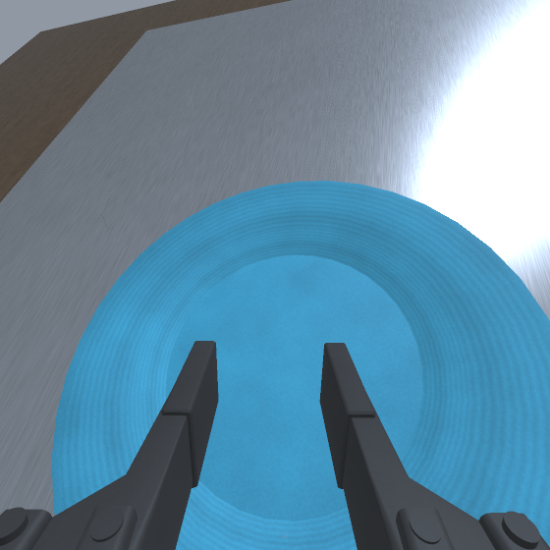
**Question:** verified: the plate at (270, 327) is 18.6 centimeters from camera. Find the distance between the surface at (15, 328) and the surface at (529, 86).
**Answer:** around 46.6 centimeters

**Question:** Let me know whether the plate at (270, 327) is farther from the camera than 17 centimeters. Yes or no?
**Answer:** yes

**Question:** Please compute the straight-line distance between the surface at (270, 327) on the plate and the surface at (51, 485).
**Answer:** around 14.9 centimeters

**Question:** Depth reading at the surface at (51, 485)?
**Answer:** around 16.9 centimeters

